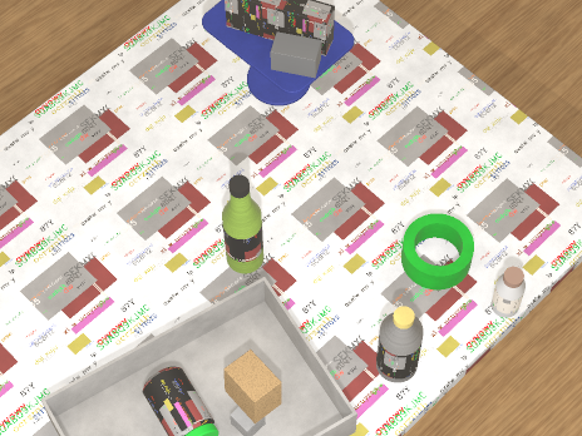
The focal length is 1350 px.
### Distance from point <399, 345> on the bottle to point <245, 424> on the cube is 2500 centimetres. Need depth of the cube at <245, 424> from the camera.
198 centimetres.

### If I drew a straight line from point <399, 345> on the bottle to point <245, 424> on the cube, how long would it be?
2500 centimetres can't be right. It looks like about 26 centimetres.

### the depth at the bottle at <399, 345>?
194 centimetres.

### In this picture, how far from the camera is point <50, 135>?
227 centimetres.

